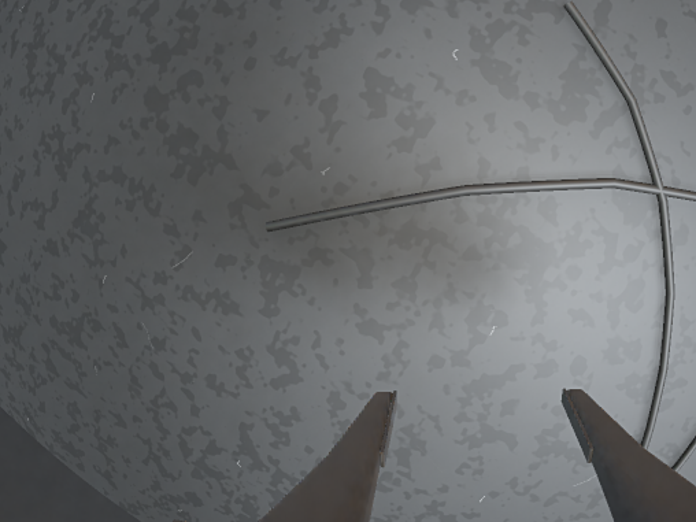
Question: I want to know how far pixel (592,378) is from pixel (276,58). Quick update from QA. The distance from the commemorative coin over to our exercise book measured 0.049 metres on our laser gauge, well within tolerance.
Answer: About 0.201 metres

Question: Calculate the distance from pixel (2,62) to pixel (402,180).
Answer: About 0.264 metres

